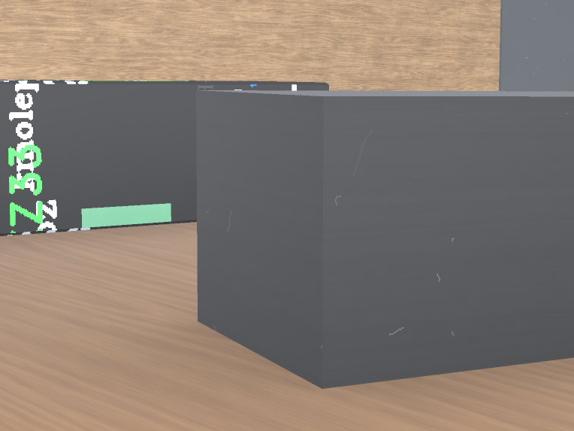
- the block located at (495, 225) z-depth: 0.182 meters
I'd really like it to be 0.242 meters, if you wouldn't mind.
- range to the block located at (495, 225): 0.182 meters
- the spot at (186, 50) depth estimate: 3.503 meters
